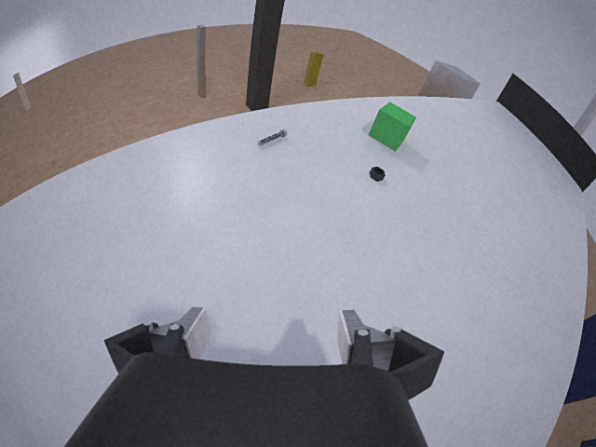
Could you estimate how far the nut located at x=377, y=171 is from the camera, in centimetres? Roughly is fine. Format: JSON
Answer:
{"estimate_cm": 29}
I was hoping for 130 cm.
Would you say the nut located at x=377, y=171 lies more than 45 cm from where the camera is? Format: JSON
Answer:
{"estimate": false}
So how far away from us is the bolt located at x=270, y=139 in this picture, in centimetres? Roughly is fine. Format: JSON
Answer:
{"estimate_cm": 28}
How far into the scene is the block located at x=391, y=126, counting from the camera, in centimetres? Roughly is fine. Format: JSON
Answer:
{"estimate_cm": 31}
